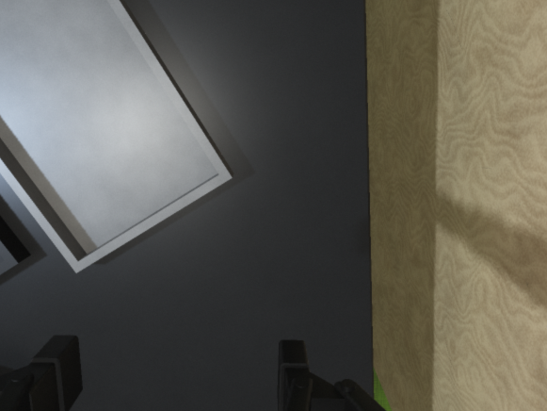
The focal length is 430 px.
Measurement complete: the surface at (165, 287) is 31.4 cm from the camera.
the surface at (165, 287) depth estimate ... 31.4 cm
